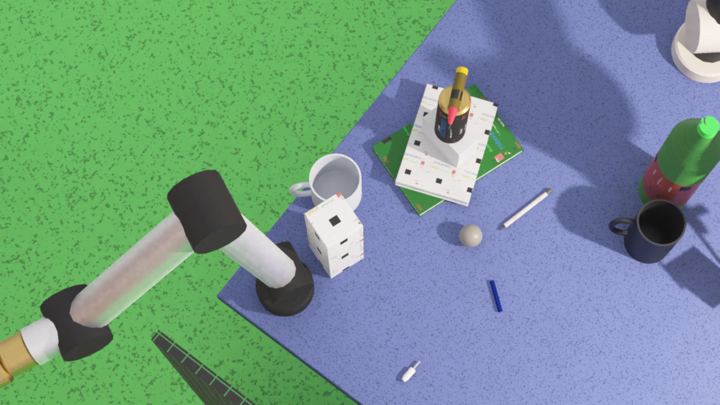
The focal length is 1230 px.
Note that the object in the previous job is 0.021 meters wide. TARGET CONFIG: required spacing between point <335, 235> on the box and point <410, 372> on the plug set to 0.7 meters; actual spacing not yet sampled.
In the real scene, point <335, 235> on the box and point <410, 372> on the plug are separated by 0.3 meters, point to point.
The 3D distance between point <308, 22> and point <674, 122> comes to 1.3 meters.
